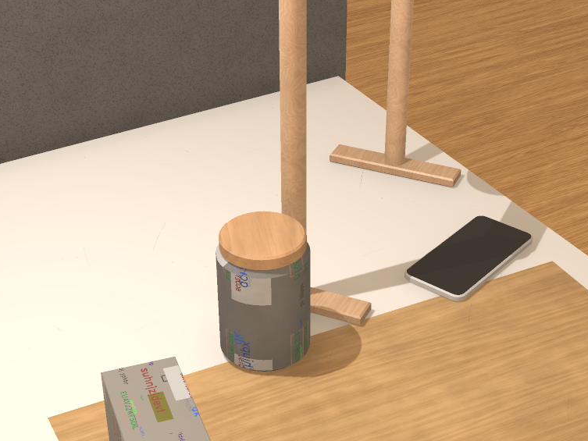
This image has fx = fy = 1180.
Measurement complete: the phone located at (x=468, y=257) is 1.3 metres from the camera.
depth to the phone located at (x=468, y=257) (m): 1.3
